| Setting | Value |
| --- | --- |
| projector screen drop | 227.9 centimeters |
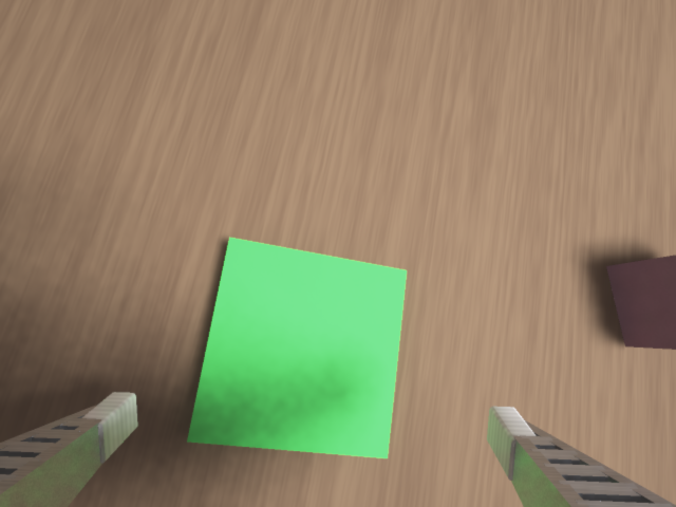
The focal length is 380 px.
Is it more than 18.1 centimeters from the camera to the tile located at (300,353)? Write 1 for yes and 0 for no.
0
